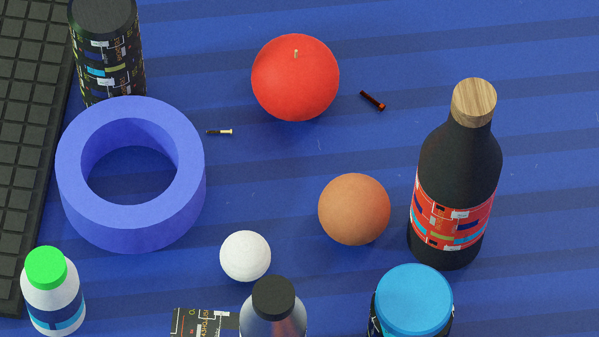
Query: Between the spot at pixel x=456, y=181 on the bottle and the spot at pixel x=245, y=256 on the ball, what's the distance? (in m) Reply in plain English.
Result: Roughly 0.19 m.
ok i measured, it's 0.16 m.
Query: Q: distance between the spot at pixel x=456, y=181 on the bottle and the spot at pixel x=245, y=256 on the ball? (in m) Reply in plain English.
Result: That's given as 0.16 m.
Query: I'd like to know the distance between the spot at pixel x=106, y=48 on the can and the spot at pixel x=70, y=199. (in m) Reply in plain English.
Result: I get 0.1 m.
